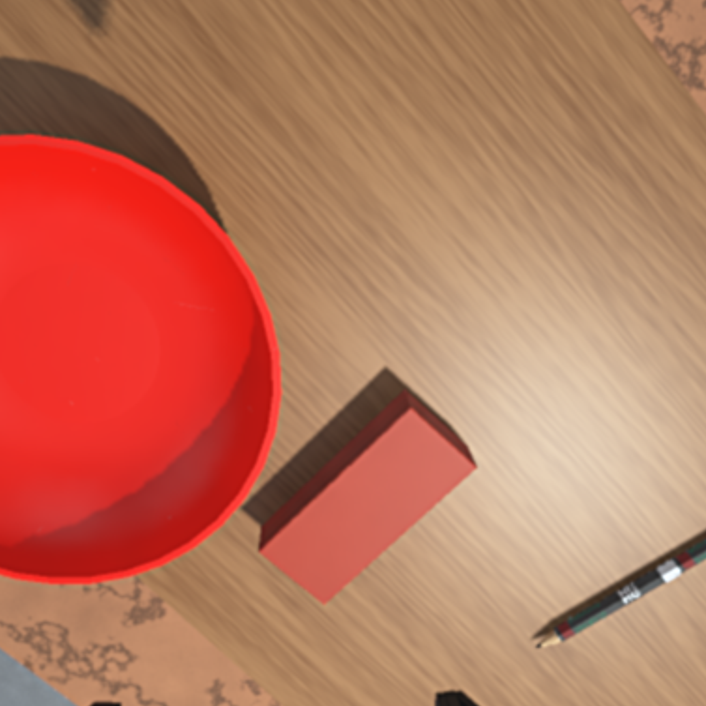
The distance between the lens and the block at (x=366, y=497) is 33.6 centimetres.
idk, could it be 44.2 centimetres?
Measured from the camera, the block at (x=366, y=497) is 33.6 centimetres away.
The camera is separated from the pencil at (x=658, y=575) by 37.3 centimetres.
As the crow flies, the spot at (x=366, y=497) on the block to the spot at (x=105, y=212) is 15.9 centimetres.
